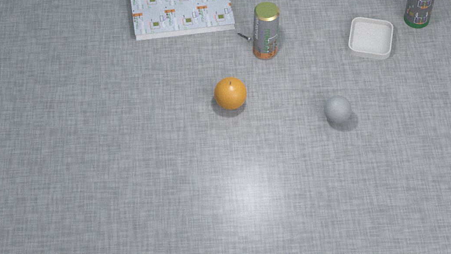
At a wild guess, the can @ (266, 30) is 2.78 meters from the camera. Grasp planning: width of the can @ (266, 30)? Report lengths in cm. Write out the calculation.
Depth: about 205.2 cm
Opposite edges: (253, 29), (278, 31)
Size in pixels = sqrt((278 - 253)^2 + (31 - 29)^2) = 25 px
Focal length: about 980 px
True size = depth * size in pixels / focal length = 205.2 * 25 / 980 = 5.2 cm
